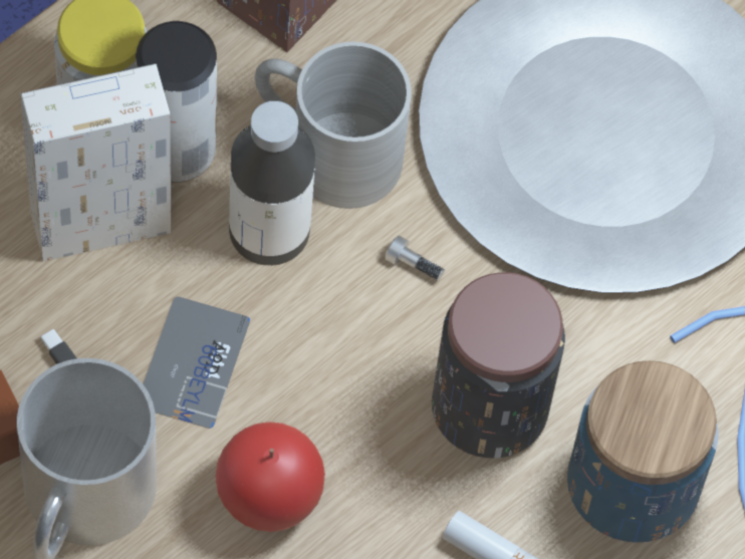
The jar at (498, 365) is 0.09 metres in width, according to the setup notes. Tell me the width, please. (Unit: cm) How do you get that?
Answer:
Physical size ≈ 9.0 cm (given)
There's nothing to calculate: the width is 9.0 cm.
